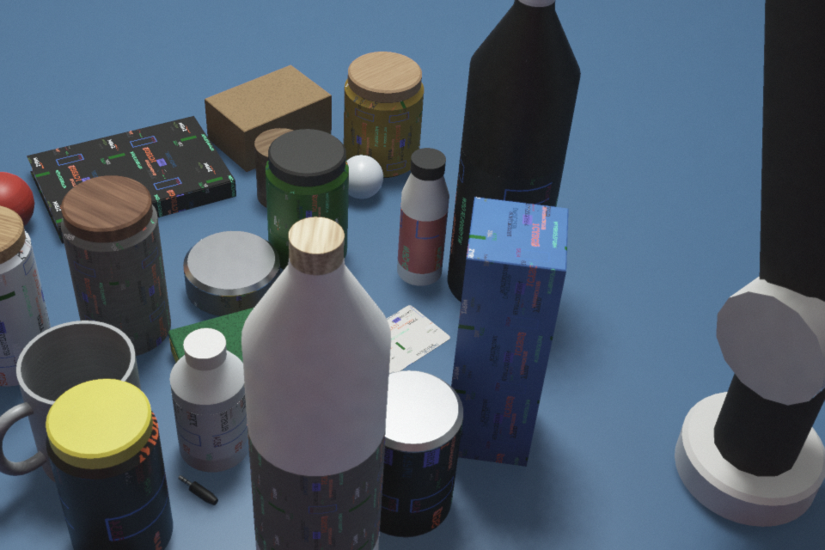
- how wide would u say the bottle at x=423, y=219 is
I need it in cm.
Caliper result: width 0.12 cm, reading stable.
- Roughly 4.1 cm. The 0.12 cm figure must have the wrong number or unit.
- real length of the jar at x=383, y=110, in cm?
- Probably 11.3 cm.
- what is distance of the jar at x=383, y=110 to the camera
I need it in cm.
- The camera is 108.3 cm from the jar at x=383, y=110.
